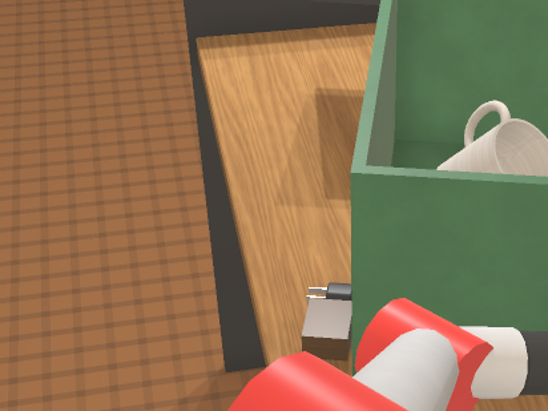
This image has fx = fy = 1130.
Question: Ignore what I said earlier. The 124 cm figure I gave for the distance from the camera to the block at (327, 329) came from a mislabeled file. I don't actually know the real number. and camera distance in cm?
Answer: About 101 cm.

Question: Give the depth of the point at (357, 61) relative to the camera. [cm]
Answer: About 146 cm.

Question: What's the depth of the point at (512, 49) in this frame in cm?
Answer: About 122 cm.

